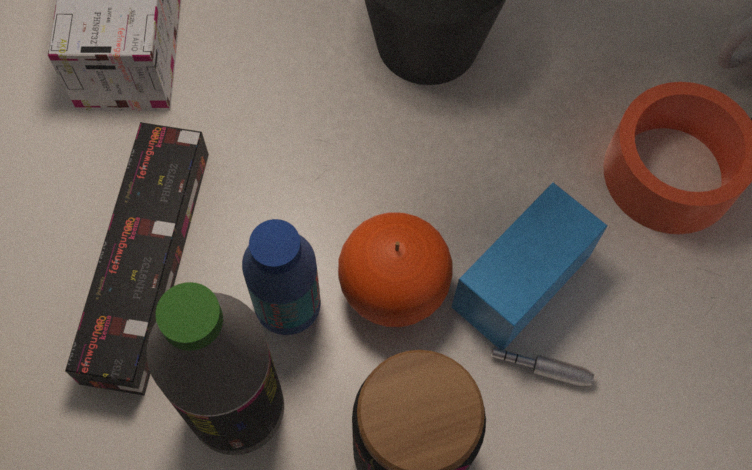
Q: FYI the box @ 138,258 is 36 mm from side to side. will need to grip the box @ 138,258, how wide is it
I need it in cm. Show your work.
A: True span ≈ 3.6 cm (from the question)
No estimate is needed, so the answer is 3.6 cm.
